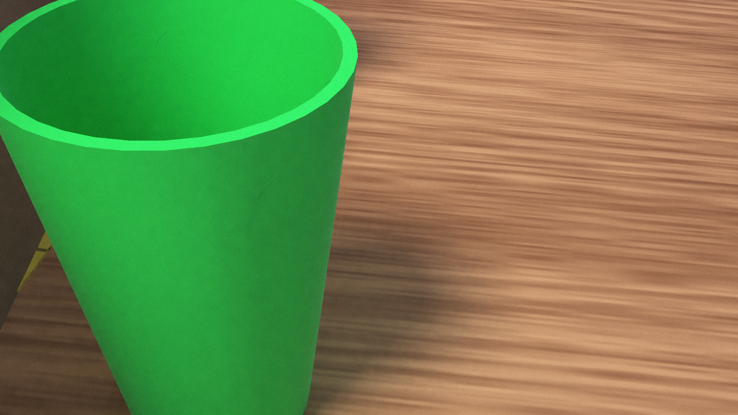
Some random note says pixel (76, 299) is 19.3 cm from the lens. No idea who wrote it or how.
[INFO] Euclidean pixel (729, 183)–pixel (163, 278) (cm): 25.7
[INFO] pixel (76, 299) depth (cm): 24.5
